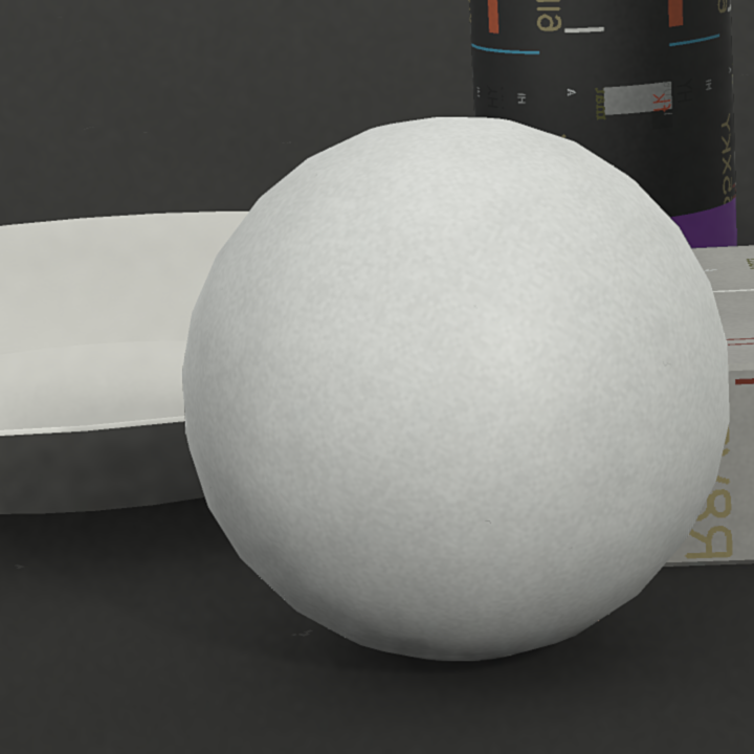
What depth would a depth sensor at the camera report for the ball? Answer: 0.32 m
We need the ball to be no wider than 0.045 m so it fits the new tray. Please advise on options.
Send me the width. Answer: 0.064 m
